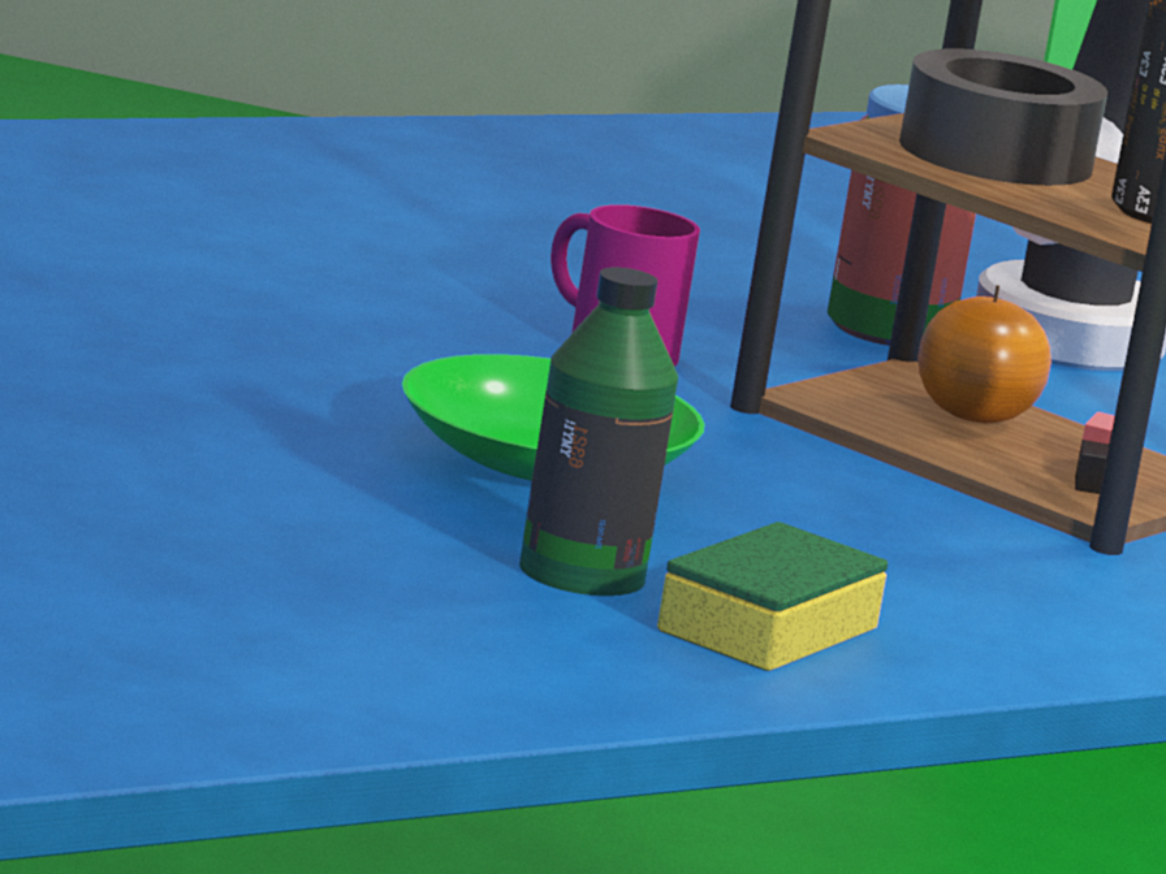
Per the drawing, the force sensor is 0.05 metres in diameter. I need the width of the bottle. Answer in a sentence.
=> The width of the bottle is 0.07 metres.
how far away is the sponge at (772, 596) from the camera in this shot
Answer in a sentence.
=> The sponge at (772, 596) sits 2.54 metres from the camera.
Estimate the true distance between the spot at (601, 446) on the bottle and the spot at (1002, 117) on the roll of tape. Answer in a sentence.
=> The Euclidean distance from the spot at (601, 446) on the bottle to the spot at (1002, 117) on the roll of tape measures 0.4 metres.
